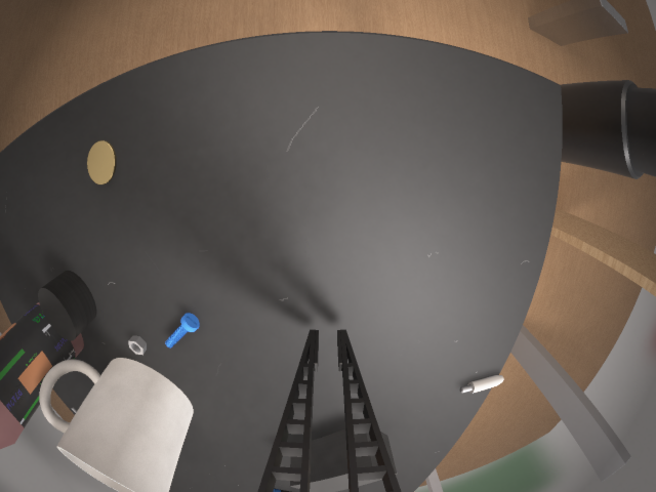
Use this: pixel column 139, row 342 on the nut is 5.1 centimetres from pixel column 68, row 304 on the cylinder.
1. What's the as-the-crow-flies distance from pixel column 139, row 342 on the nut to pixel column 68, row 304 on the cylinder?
5.1 centimetres, as you mentioned.
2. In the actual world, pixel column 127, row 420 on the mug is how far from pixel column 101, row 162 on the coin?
I get 14.1 centimetres.
